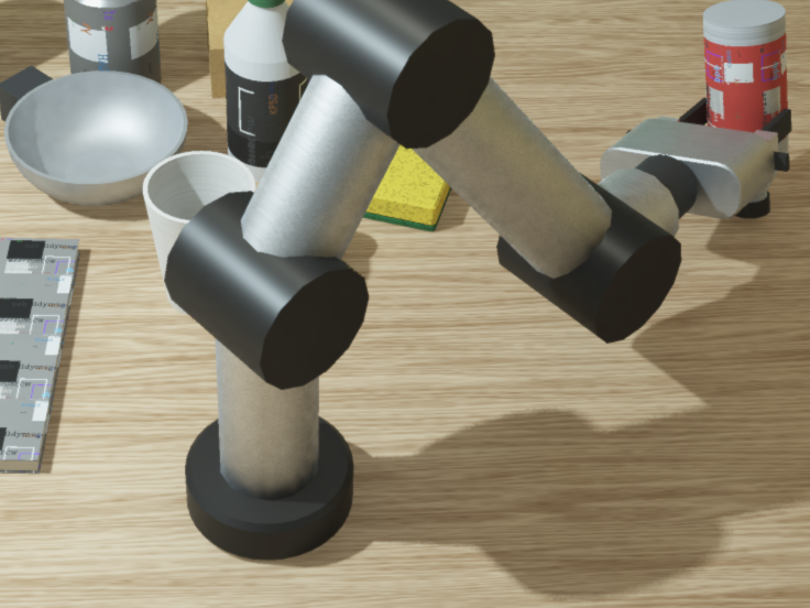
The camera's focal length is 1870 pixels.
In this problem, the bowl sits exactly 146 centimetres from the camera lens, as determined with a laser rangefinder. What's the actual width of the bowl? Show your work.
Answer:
Distance from the camera = 146.0 cm (from the question)
Opposite edges: (4, 138), (185, 138)
Span in pixels = 185 - 4 = 181 px
Physical span = distance from the camera * span in pixels / focal length = 146.0 * 181 / 1870 = 14.1 cm
